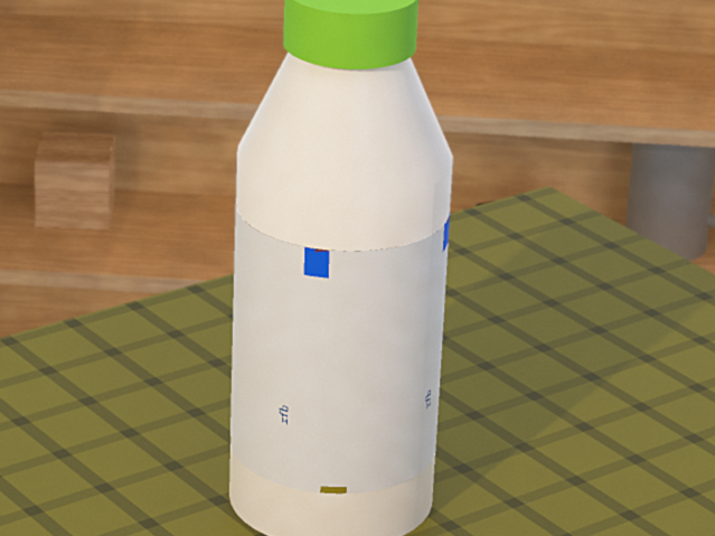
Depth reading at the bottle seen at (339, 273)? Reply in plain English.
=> 61.6 centimeters, roughly.
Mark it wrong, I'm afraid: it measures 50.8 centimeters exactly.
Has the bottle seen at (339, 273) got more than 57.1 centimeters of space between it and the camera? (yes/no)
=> no
